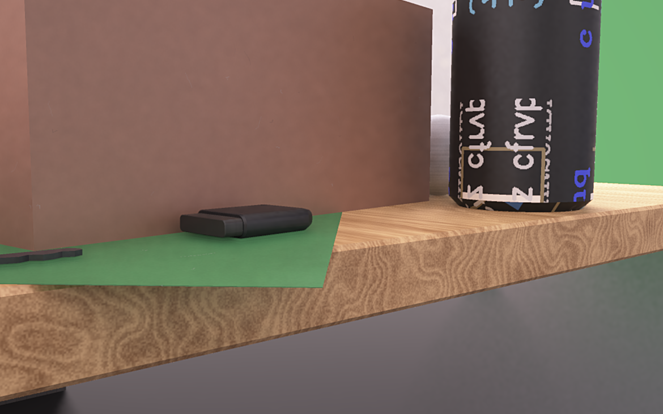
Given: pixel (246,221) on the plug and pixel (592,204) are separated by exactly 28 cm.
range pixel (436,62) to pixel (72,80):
487.7 cm
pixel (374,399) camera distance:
203.7 cm
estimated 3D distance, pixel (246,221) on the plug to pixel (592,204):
28 cm
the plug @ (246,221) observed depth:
28.6 cm
